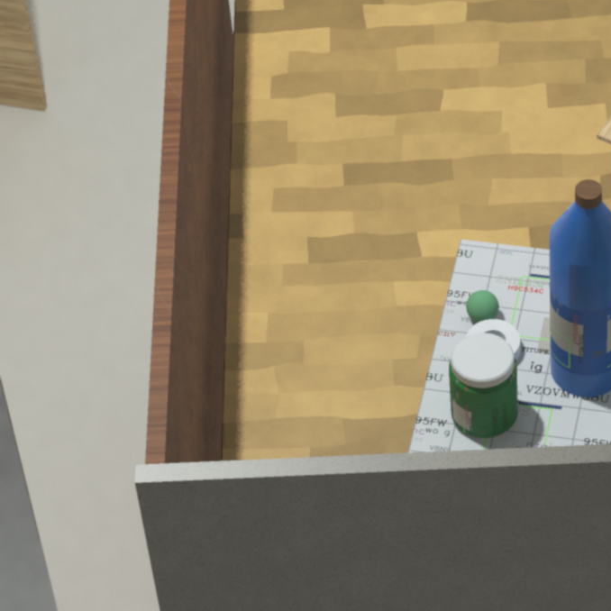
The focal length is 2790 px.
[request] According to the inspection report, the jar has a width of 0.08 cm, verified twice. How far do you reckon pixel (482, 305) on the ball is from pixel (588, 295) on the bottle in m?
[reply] 0.22 metres
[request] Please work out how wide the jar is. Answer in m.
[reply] 0.08 cm can't be right. It looks like about 0.08 metres.
